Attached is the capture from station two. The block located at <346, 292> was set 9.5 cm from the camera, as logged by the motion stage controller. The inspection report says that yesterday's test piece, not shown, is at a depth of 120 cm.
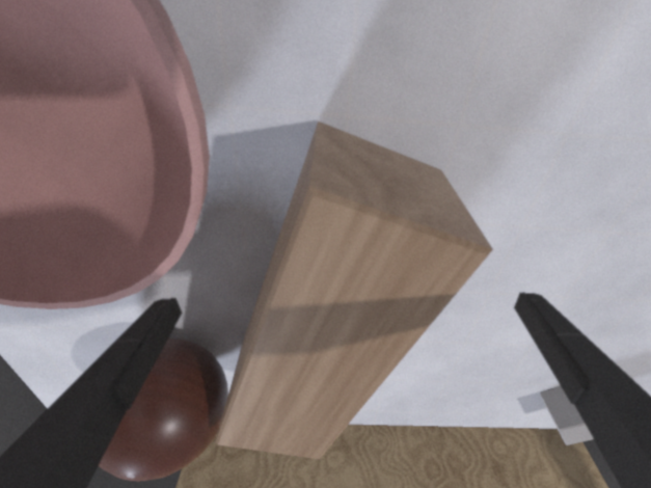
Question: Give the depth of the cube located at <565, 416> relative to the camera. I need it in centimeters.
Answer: 20.8 cm.

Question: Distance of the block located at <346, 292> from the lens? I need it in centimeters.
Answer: It's 9.5 cm away.

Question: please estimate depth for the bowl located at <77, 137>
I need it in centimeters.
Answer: The camera is 12.5 cm from the bowl located at <77, 137>.

